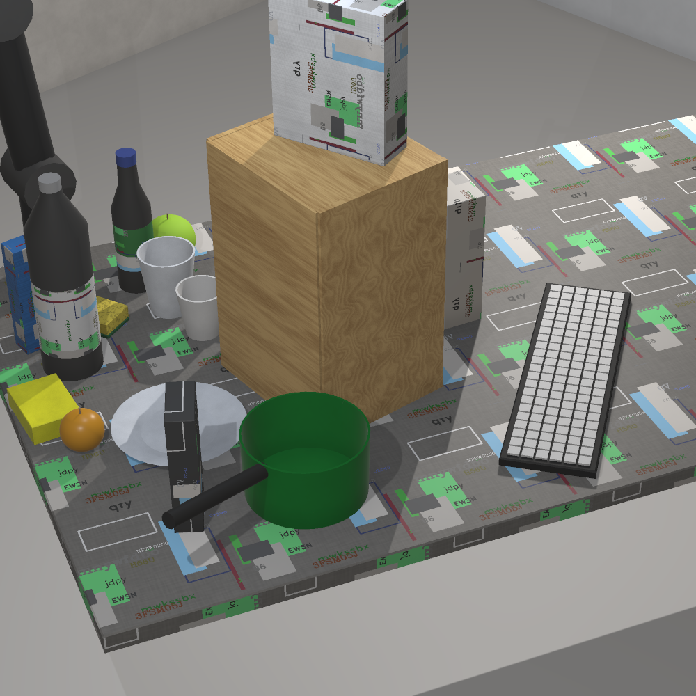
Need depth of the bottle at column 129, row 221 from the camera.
2.61 m.
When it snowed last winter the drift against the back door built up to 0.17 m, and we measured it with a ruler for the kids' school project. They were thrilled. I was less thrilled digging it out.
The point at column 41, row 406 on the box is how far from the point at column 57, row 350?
0.1 m.
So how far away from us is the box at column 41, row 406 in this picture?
2.41 m.
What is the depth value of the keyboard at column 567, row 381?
2.46 m.
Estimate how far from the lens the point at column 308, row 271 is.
2.23 m.
